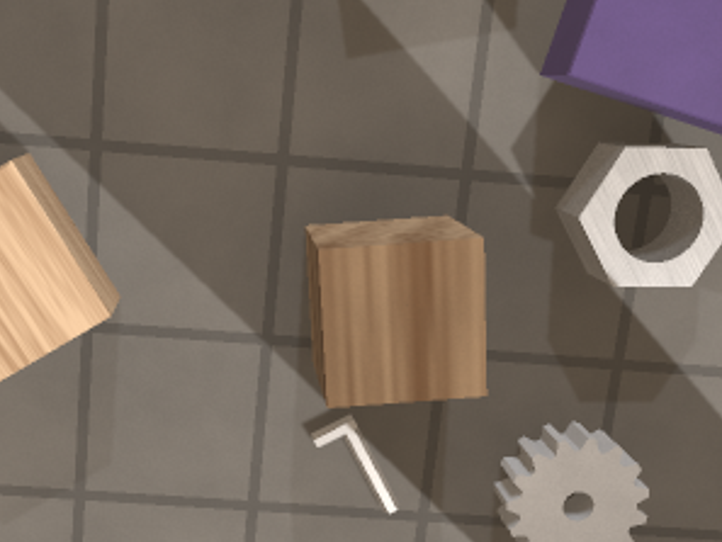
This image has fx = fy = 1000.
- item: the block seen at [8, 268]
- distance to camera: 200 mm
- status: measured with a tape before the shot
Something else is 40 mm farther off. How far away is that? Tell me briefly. It works out to 240 mm.
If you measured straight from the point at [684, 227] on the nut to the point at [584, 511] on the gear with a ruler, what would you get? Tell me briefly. I get 70 mm.
